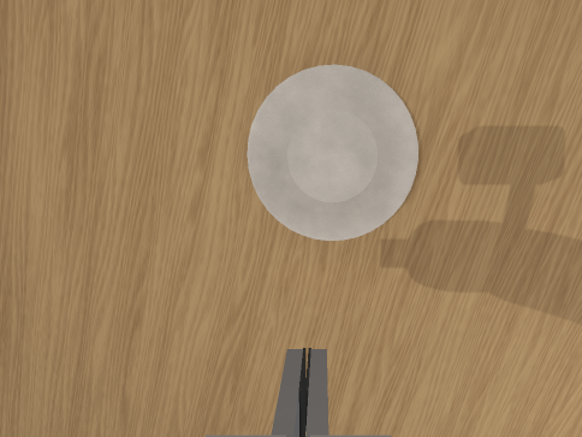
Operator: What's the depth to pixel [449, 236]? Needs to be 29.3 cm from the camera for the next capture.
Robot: 32.4 cm
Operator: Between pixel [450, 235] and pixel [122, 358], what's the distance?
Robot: 34.8 cm
